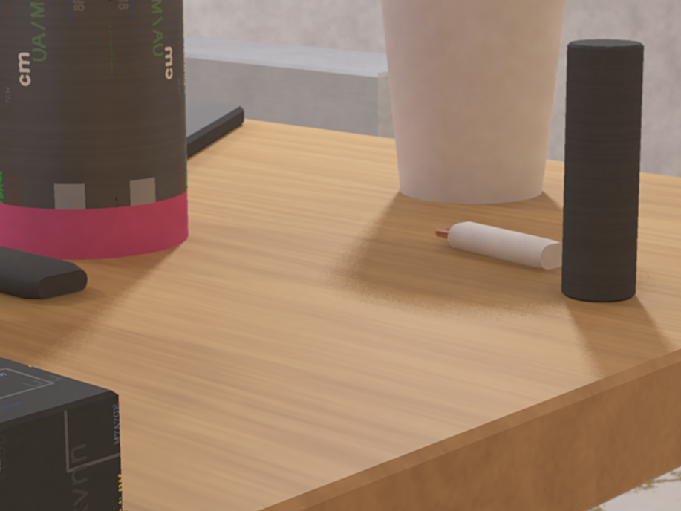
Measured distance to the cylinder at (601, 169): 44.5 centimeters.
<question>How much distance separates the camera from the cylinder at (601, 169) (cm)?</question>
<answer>44.5 centimeters</answer>
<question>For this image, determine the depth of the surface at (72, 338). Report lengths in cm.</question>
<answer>42.2 centimeters</answer>
